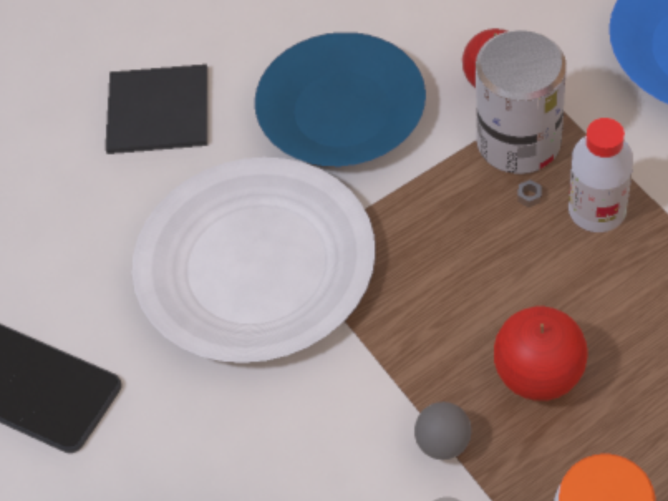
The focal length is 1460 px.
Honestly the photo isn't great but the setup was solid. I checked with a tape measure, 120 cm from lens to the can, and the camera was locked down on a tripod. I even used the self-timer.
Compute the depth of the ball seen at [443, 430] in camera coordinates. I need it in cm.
109.8 cm.
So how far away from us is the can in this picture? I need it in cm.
120 cm.
